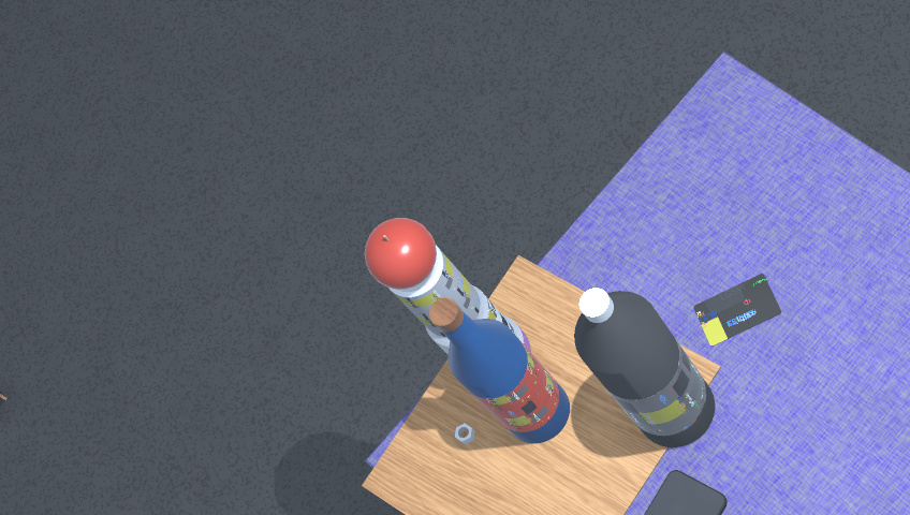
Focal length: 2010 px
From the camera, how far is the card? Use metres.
2.21 m
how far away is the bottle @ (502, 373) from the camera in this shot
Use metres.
2.07 m
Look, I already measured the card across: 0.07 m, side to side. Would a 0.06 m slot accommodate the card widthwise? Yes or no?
No
